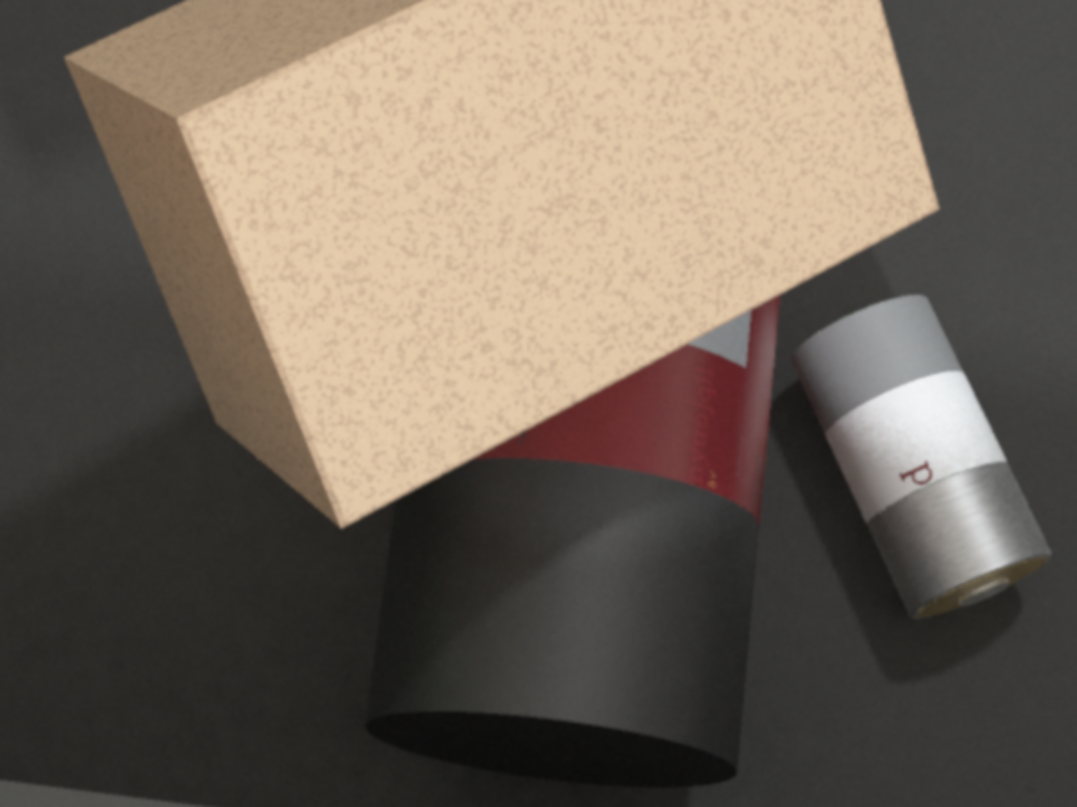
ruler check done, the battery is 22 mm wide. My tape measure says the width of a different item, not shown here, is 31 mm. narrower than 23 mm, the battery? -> Yes
